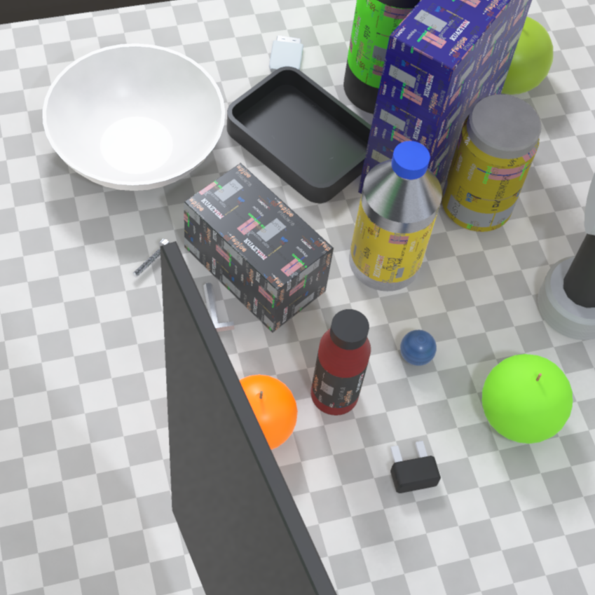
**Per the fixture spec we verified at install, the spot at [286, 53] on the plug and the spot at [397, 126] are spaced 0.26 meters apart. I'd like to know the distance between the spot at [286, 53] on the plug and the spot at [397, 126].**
From what you told me, 0.26 meters.

